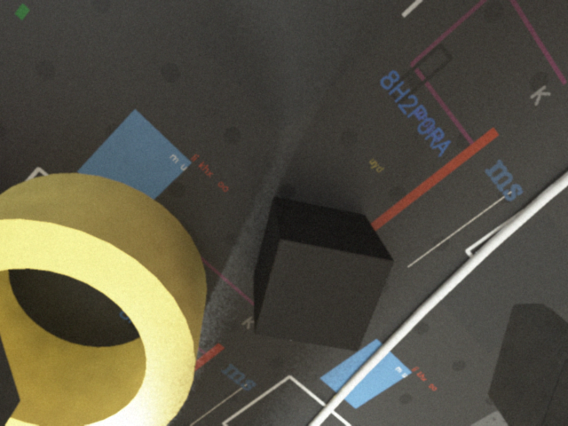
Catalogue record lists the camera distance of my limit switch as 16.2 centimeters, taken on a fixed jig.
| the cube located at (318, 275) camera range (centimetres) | 15.3 |
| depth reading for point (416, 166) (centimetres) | 18.5 |
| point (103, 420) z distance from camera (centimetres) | 16.7 |
